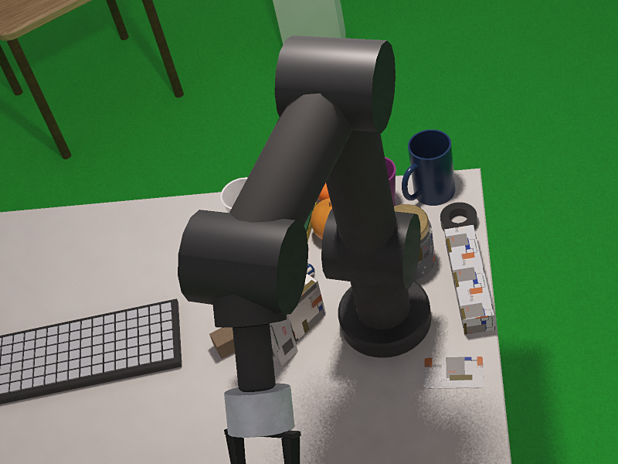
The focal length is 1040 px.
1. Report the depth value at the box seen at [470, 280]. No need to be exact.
approximately 63 inches
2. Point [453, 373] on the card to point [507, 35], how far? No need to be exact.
approximately 68 inches
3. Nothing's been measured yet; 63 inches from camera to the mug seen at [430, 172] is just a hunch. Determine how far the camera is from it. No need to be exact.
approximately 67 inches
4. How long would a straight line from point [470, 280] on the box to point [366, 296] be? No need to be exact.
approximately 7 inches
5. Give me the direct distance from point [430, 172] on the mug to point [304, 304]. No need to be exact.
approximately 12 inches
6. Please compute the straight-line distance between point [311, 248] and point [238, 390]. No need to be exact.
approximately 23 inches
